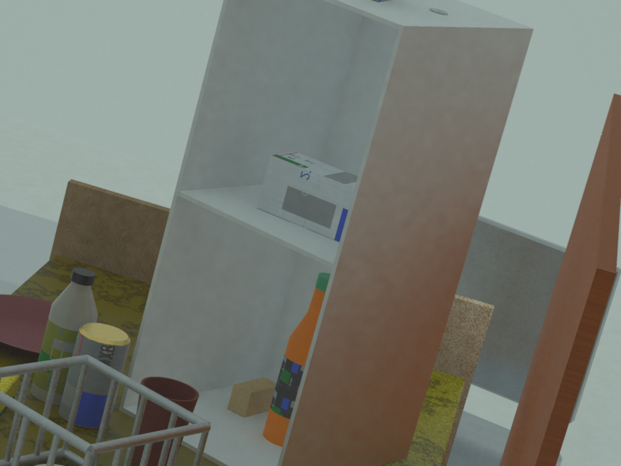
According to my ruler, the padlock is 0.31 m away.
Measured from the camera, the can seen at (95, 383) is 2.69 m away.
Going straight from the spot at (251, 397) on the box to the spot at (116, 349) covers 0.26 m.
